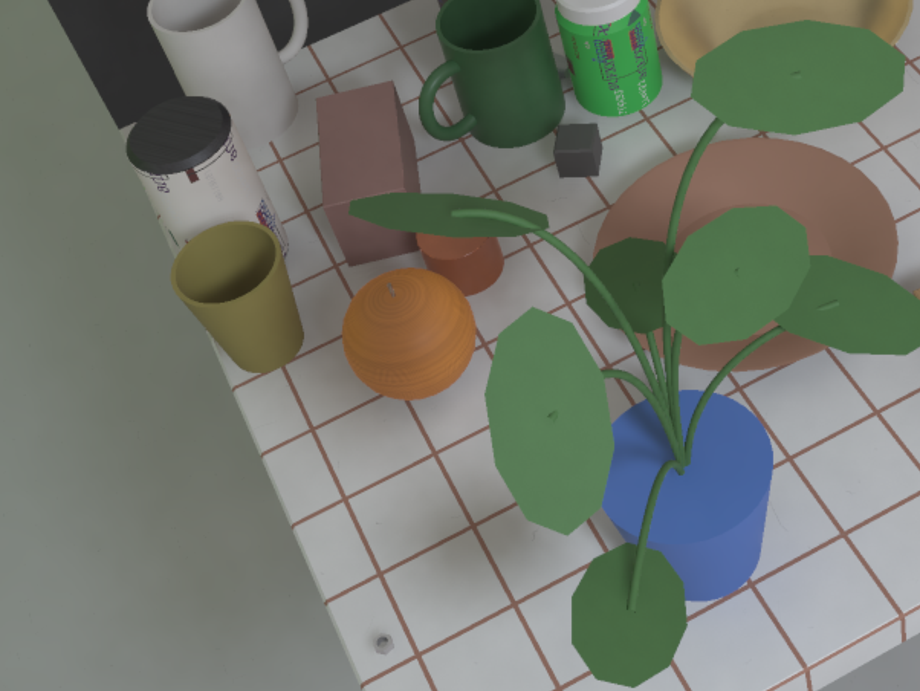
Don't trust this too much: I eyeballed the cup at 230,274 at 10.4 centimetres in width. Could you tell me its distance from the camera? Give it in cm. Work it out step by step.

True span ≈ 6.2 cm
Edge pixels: (206, 329), (284, 263)
Span in pixels = √((284 − 206)² + (329 − 263)²) = 102 px
Focal length ≈ 1650 px
Distance = focal length × true span / span in pixels = 1650 × 6.2 / 102 = 100.3 cm
